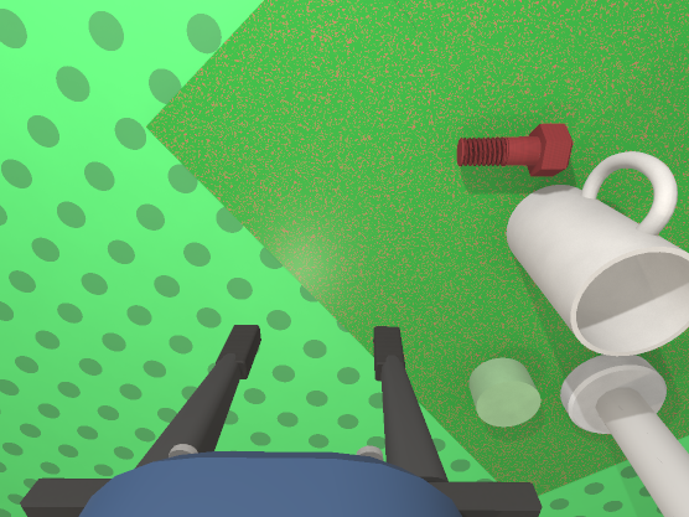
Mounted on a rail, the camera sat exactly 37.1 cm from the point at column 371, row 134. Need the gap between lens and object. 37.1 cm.
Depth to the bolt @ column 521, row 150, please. 33.6 cm.
